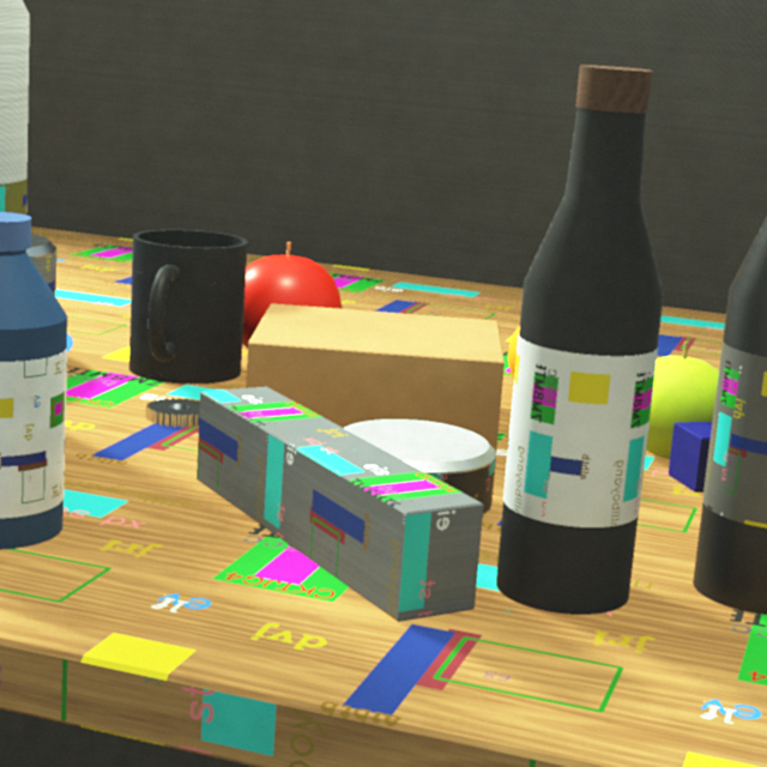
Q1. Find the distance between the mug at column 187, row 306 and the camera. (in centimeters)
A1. Around 100.7 cm.

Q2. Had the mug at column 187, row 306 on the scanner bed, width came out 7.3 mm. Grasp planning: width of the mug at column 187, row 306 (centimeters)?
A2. I think there's been a mix-up: it looks like 7.3 cm, not 7.3 mm.

